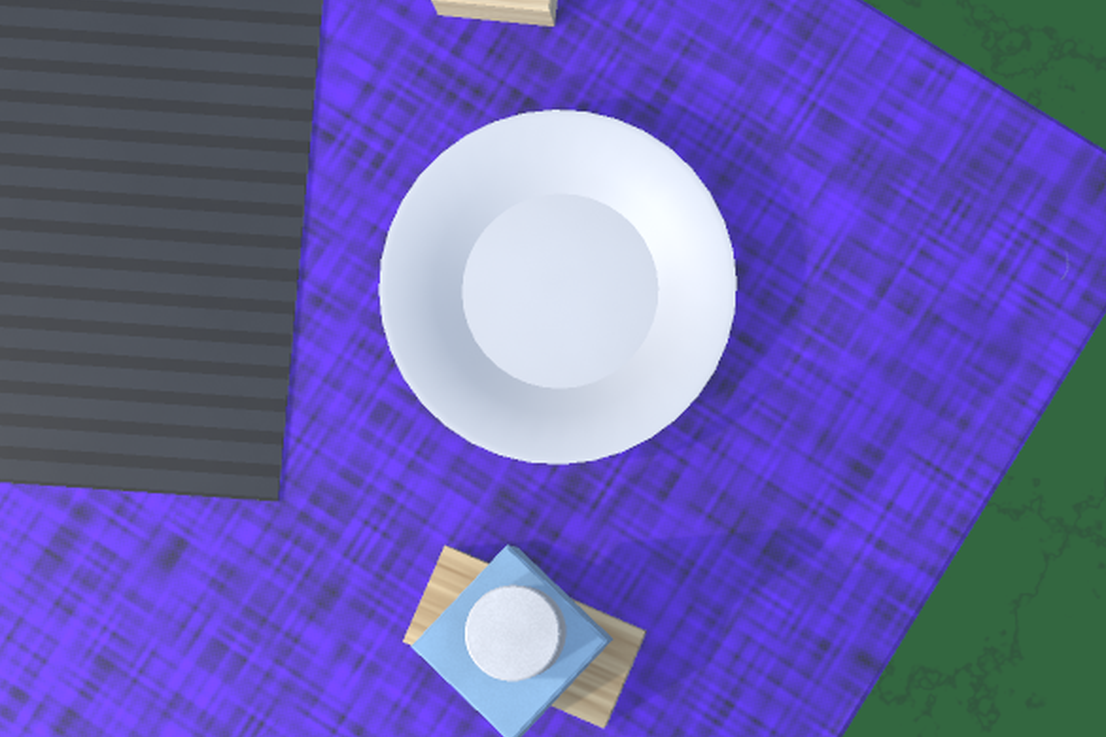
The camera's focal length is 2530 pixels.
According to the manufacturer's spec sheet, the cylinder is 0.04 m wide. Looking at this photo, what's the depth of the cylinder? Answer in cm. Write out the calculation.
Real size = 4.0 cm (given)
Opposite edges: (466, 634), (564, 634)
Size in pixels = 564 - 466 = 98 px
Depth = focal length * real size / size in pixels = 2530 * 4.0 / 98 = 103.3 cm
